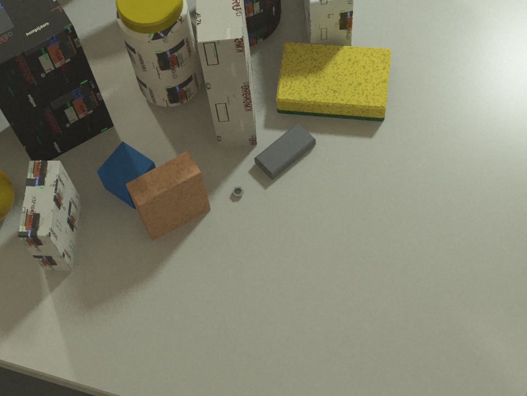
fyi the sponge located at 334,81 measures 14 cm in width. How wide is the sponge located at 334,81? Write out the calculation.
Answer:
True size = 14.0 cm, as given
So the width is 14.0 cm.
